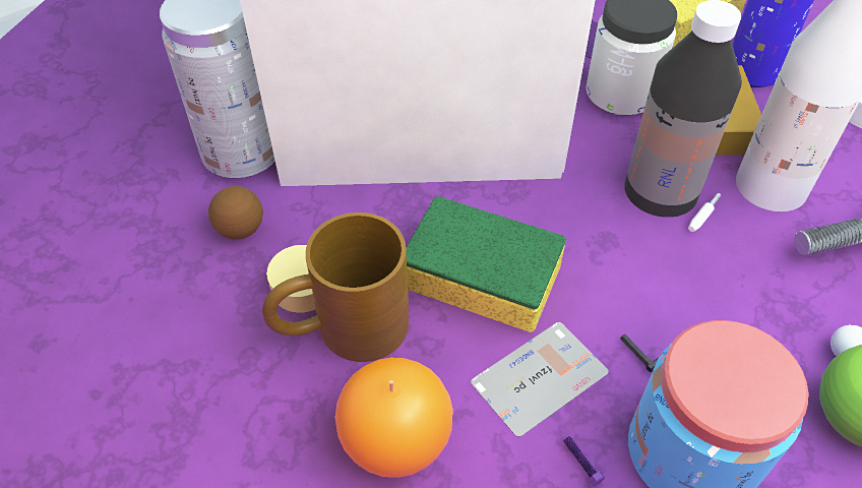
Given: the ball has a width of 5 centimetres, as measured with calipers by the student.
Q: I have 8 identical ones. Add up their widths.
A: 40 centimetres
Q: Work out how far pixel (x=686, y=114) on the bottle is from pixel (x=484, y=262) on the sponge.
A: 22 centimetres
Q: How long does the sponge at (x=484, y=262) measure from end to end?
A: 13 centimetres
